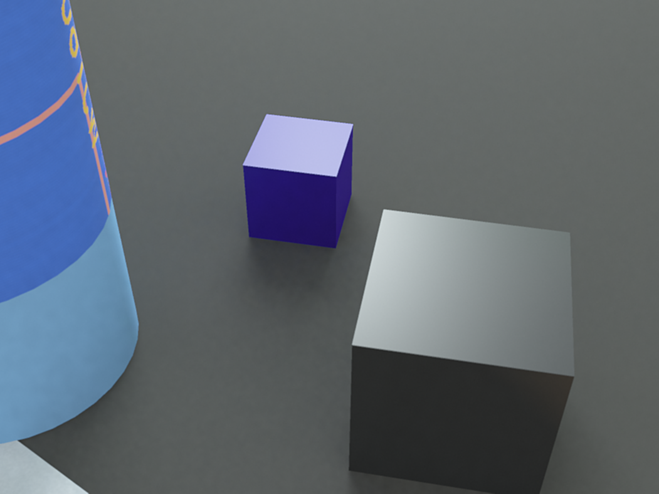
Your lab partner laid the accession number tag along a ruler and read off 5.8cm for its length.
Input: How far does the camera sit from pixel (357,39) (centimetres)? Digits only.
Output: 32.5
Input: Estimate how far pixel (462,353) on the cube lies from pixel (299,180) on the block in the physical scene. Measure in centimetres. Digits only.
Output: 8.4
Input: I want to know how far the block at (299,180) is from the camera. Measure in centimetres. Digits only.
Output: 22.1
